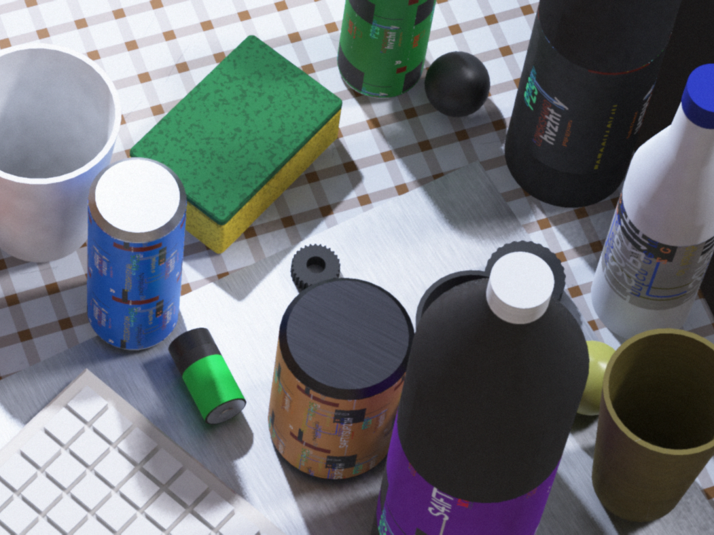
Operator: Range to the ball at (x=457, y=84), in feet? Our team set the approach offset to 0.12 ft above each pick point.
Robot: Depth: 5.8 ft.
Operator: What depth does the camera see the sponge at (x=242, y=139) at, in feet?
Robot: Close to 5.6 ft.
